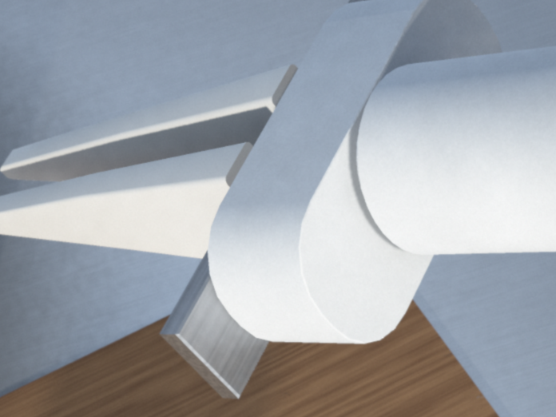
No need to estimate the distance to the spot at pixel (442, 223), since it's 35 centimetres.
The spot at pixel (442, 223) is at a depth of 35 centimetres.
